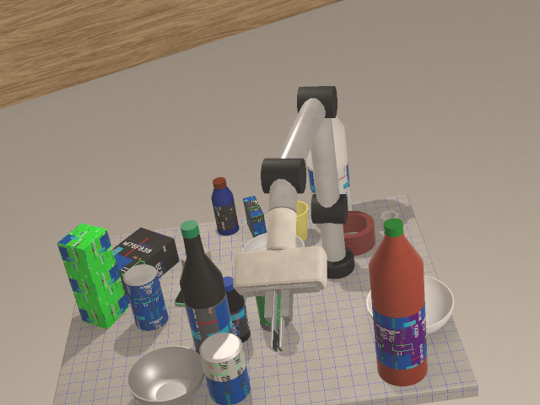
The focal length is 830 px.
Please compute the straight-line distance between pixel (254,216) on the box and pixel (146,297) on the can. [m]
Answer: 0.33
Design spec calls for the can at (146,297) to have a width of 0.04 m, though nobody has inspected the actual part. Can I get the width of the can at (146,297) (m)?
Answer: 0.06
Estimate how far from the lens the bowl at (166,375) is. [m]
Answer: 1.52
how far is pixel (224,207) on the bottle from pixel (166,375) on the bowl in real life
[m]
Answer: 0.46
